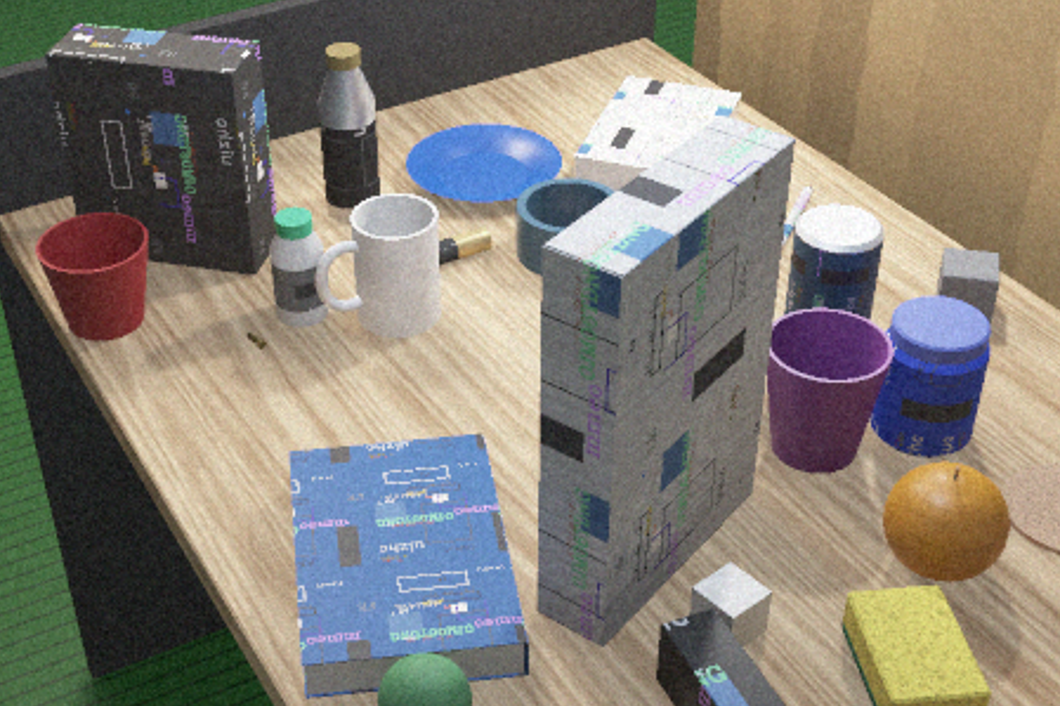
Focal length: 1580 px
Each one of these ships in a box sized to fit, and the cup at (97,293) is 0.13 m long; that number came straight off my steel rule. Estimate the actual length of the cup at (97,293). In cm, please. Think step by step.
Real size = 13.0 cm (your figure)
So the length is 13.0 cm.
